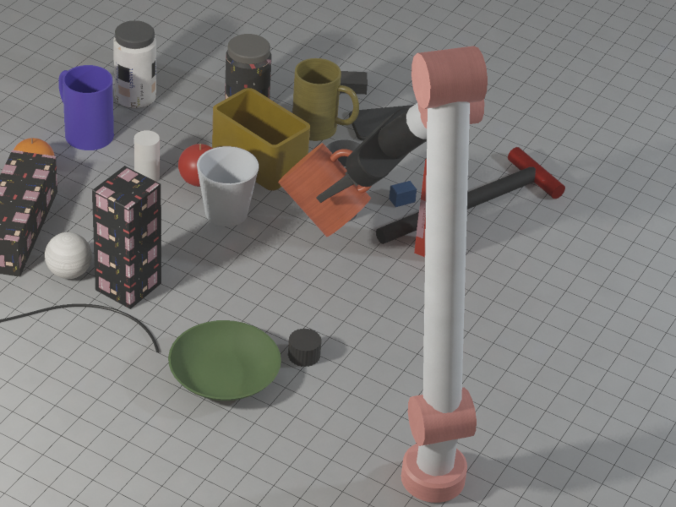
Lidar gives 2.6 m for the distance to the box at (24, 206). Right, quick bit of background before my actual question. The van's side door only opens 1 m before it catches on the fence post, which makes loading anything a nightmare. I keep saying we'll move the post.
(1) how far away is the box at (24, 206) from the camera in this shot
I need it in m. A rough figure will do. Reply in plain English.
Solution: Along the camera's viewing axis, the box at (24, 206) is 2.6 m out.
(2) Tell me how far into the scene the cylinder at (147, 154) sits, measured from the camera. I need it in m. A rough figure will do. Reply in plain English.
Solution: The range from the camera to the cylinder at (147, 154) is 2.7 m.
